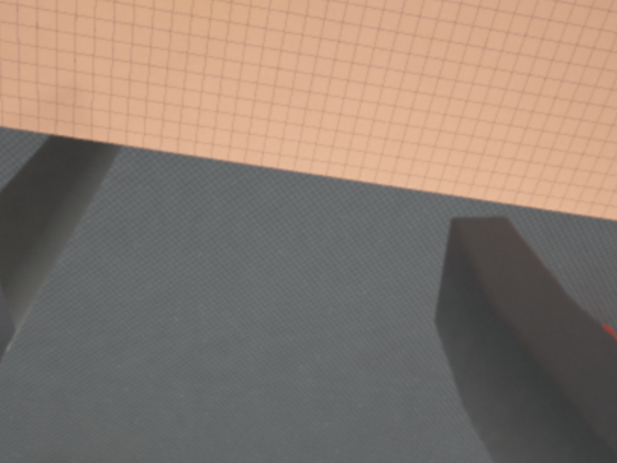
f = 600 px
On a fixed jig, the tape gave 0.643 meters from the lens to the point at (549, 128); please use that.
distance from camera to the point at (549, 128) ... 0.643 meters
